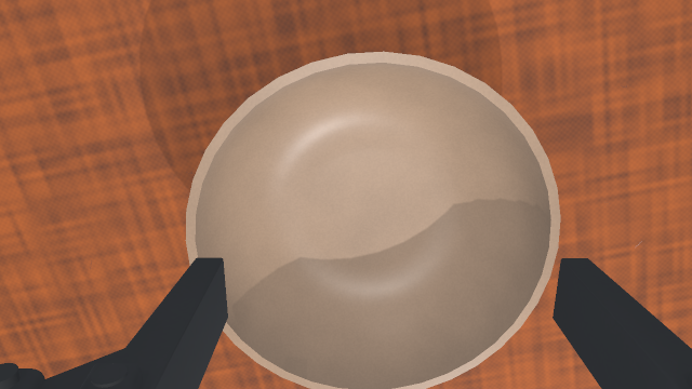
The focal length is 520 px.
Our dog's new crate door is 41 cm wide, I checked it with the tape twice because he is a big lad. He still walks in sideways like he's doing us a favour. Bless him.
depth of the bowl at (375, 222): 19 cm
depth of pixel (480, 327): 19 cm
